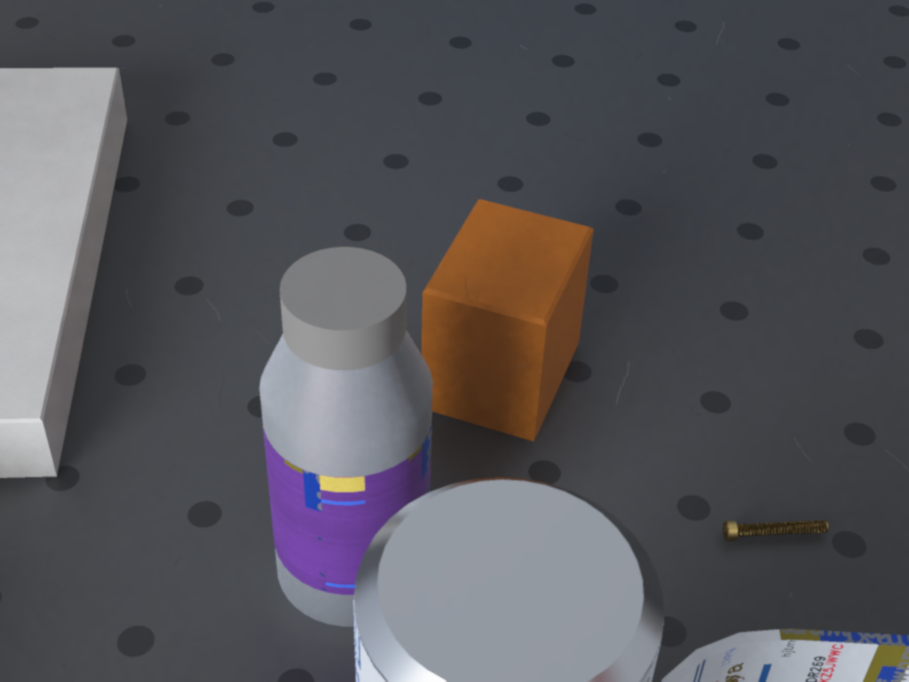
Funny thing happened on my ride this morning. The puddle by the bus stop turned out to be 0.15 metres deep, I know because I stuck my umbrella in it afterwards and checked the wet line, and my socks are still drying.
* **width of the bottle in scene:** 0.04 metres
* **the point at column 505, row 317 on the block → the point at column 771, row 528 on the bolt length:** 0.1 metres
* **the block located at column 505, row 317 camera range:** 0.4 metres
